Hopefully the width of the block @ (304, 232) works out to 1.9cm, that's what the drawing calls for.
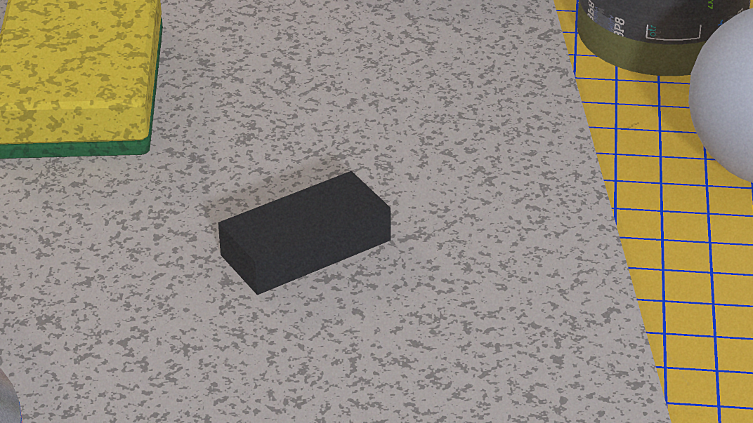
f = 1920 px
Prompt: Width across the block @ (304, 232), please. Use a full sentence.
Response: The true width of the block @ (304, 232) is 2.9cm.

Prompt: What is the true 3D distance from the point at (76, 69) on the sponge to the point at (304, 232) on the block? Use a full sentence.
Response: The 3D distance between the point at (76, 69) on the sponge and the point at (304, 232) on the block comes to 12.4cm.

